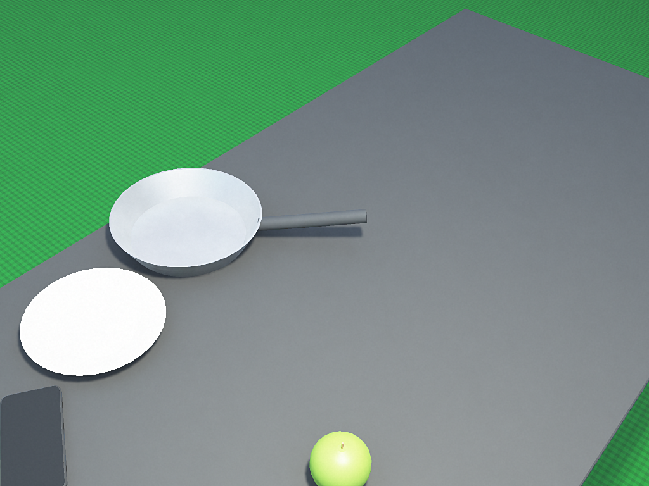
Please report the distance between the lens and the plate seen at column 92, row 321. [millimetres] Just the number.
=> 1059
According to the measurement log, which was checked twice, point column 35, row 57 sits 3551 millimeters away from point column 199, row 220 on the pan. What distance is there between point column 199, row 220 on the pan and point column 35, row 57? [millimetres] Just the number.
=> 3551
